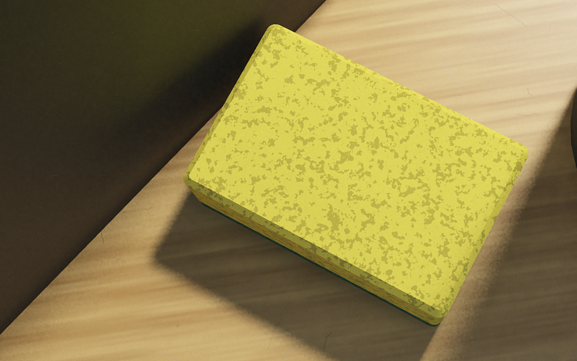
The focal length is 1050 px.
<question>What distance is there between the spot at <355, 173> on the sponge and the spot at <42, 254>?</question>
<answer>10 cm</answer>
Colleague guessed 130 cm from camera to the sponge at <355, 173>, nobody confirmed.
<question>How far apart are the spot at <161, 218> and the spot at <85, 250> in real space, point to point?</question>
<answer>About 3 cm, straight-line.</answer>
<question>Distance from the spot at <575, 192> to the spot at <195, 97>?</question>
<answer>I'd say 12 cm.</answer>
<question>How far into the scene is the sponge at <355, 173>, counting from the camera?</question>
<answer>31 cm.</answer>
